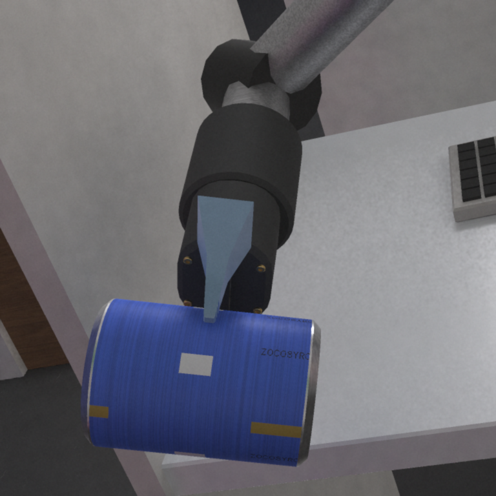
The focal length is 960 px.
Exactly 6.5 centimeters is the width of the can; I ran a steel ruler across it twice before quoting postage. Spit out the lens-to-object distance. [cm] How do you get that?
Actual span ≈ 6.5 cm (given)
Opposite edges: (191, 455), (205, 322)
Span in the image = √((205 − 191)² + (455 − 322)²) = 134 px
Distance from the camera = focal length × actual span / span in the image = 960 × 6.5 / 134 = 46.6 cm
